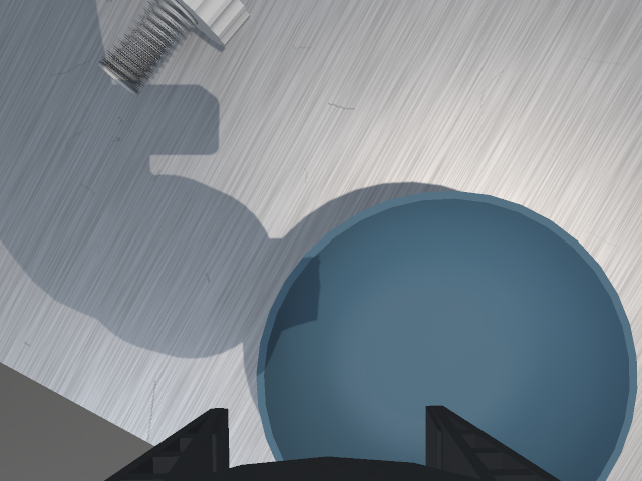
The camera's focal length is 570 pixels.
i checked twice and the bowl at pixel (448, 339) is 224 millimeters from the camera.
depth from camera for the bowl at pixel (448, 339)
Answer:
224 millimeters from the camera.
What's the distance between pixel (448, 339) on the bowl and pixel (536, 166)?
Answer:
75 millimeters
